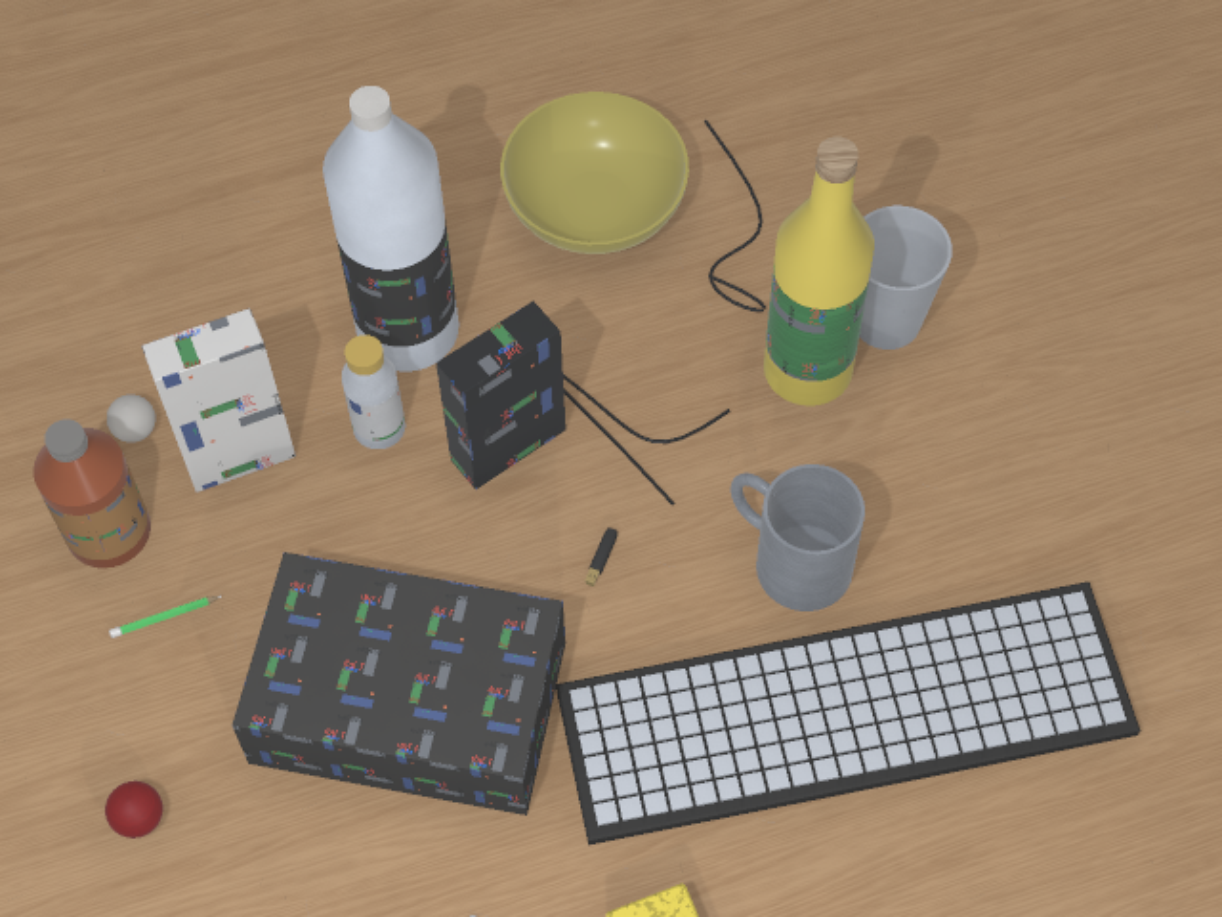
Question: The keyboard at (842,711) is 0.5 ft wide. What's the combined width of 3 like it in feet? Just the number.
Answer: 1.5

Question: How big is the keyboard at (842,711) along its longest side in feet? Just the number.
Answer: 1.7

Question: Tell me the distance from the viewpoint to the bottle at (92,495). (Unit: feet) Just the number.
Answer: 6.3

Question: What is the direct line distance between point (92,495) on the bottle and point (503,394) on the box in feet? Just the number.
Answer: 1.2

